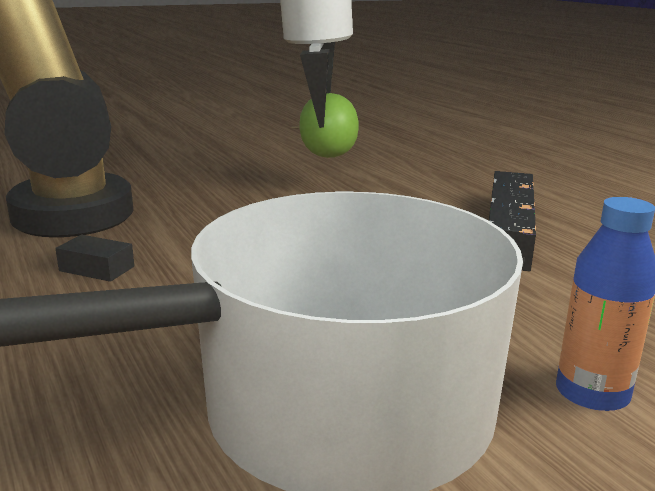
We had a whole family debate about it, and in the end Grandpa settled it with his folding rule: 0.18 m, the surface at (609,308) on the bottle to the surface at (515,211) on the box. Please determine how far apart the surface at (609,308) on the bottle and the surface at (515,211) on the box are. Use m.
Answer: 0.18 m
